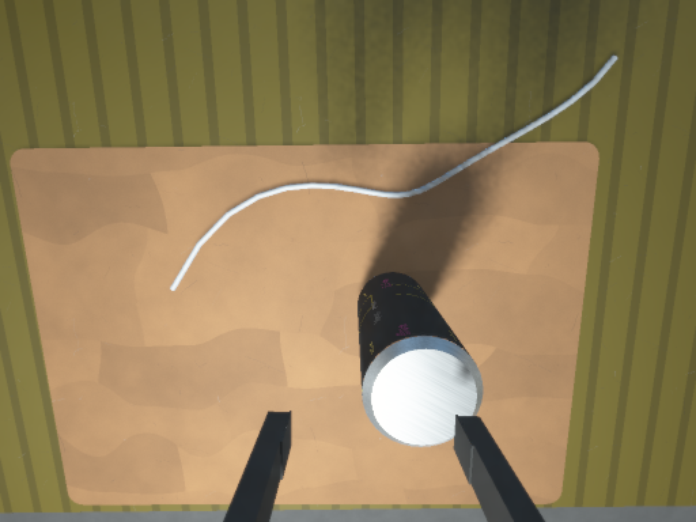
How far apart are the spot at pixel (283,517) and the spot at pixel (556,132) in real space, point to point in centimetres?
117.3 cm

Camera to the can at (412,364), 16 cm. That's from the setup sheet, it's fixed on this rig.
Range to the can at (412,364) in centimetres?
16 cm

